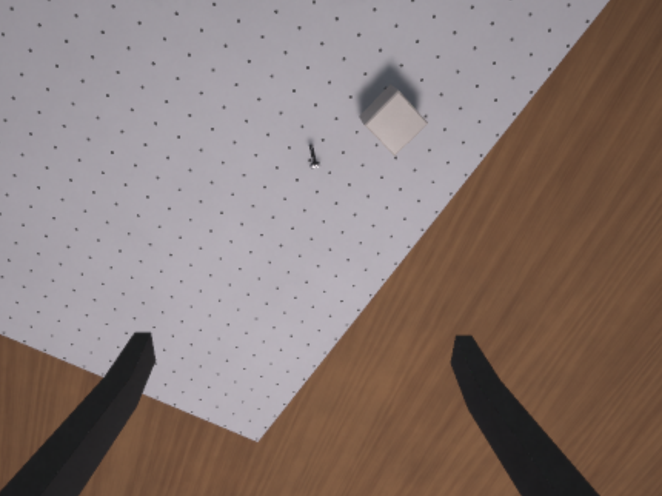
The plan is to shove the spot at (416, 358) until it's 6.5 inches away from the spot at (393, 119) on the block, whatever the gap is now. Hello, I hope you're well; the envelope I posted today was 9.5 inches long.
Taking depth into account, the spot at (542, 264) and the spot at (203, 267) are 10.1 inches apart.
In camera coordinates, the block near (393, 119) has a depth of 11.8 inches.
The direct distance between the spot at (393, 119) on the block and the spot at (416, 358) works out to 8.1 inches.
